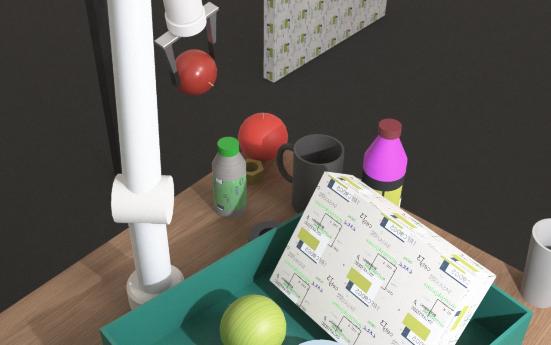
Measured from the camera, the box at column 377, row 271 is 810 millimetres away.
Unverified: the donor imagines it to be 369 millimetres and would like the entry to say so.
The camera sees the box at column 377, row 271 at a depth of 810 millimetres.
